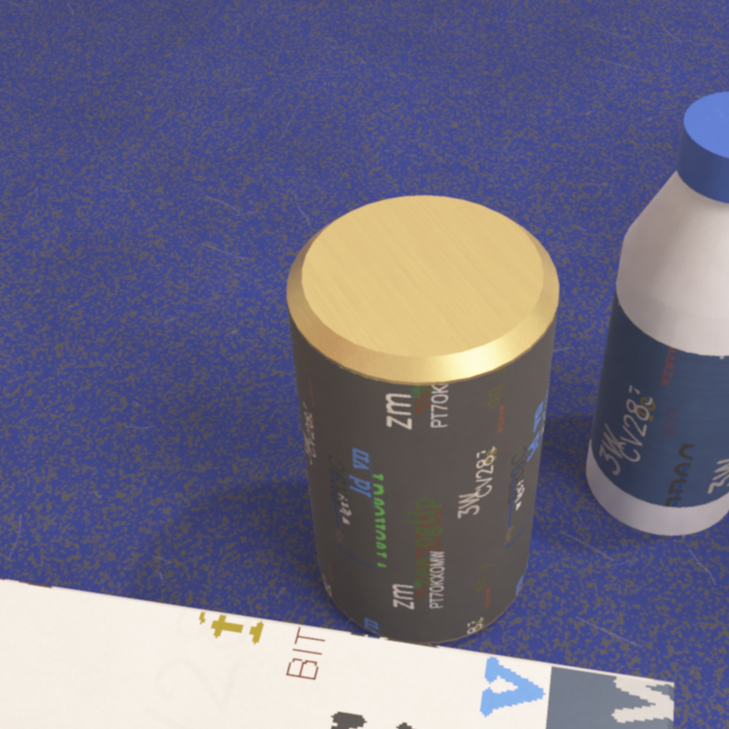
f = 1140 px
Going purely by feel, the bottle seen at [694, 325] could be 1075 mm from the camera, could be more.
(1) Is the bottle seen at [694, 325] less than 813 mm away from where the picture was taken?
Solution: yep
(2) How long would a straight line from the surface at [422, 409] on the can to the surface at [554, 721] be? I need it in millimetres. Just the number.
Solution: 117
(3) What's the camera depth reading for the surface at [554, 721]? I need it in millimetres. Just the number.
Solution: 151
